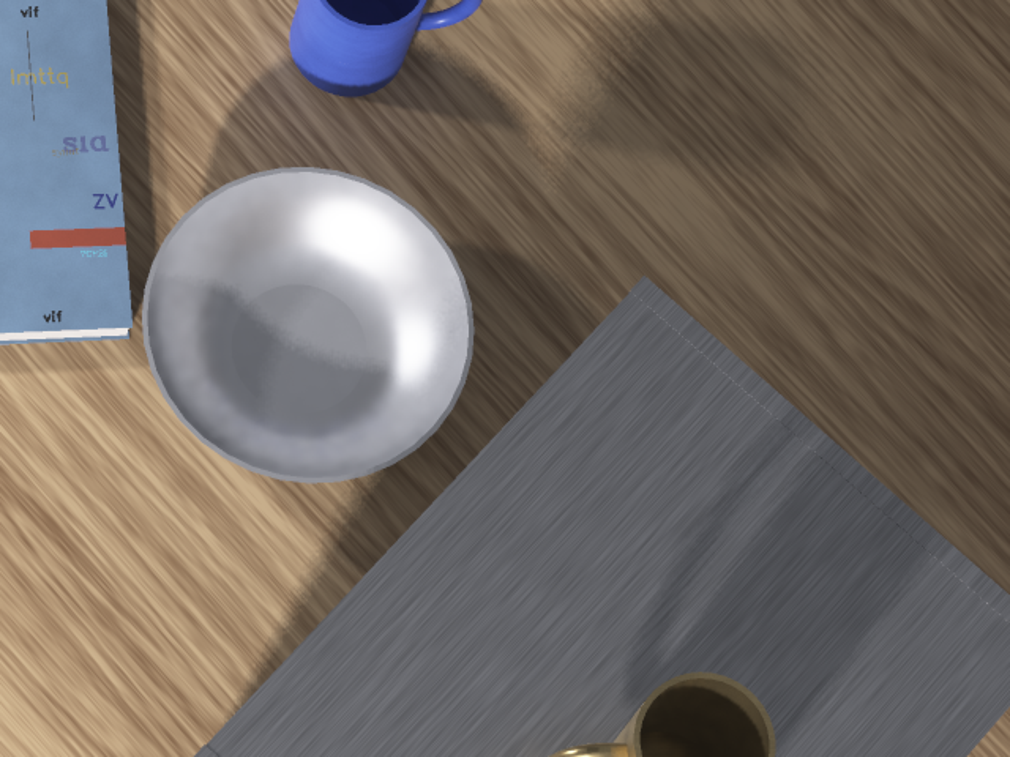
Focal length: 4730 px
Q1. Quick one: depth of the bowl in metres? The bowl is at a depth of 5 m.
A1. 5

